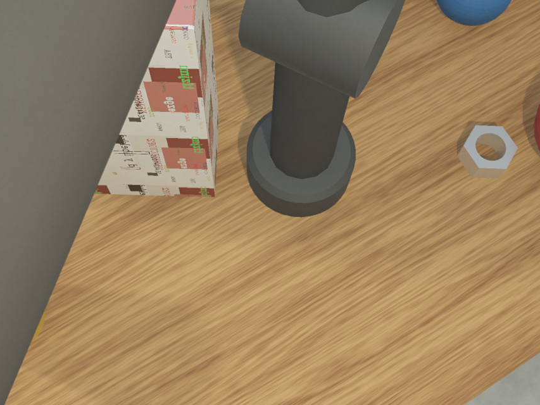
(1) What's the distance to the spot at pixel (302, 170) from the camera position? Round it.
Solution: 44 centimeters
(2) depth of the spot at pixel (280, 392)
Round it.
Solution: 44 centimeters
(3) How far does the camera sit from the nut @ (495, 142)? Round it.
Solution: 50 centimeters
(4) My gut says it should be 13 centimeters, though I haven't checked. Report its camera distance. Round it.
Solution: 50 centimeters
